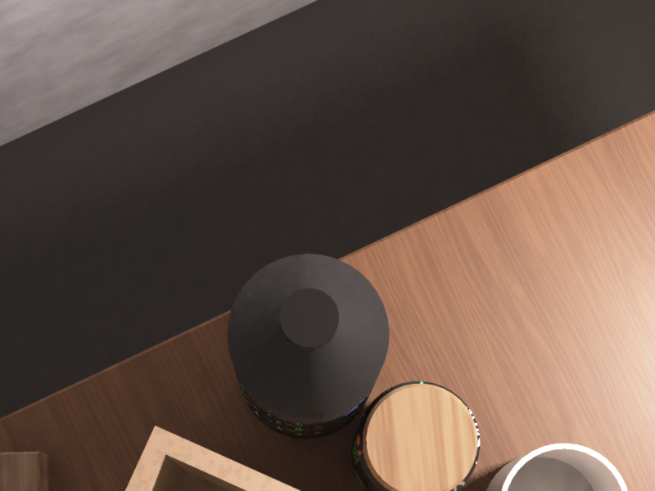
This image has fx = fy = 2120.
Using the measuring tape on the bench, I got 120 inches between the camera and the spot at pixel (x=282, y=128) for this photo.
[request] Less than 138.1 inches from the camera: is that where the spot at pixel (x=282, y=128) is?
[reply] Yes
